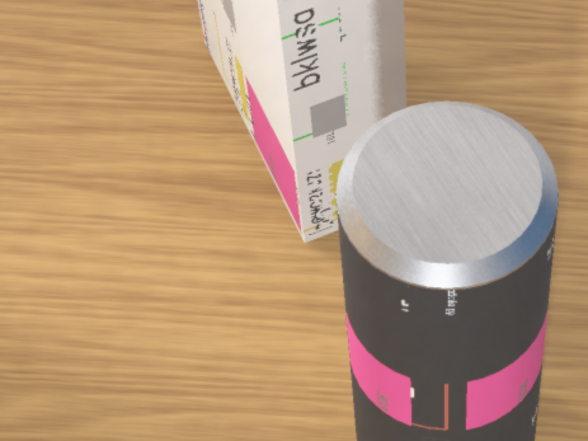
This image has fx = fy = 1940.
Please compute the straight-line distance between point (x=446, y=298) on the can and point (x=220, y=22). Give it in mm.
184
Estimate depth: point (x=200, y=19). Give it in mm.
658
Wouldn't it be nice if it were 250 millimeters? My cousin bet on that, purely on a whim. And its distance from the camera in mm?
658
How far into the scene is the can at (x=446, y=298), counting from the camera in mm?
450
